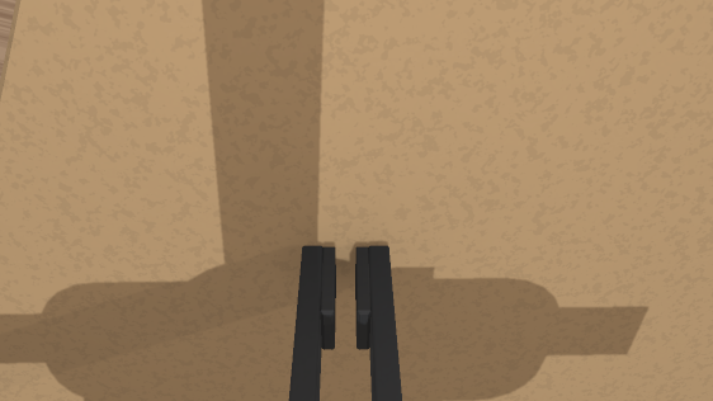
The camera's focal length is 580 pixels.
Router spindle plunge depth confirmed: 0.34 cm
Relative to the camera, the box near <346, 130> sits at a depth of 9 cm.
